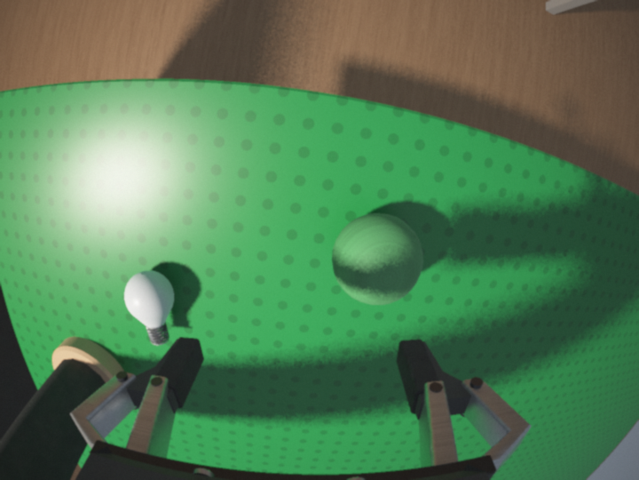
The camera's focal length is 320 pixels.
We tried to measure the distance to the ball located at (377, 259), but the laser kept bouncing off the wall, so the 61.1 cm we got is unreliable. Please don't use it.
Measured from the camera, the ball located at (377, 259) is 17 cm away.
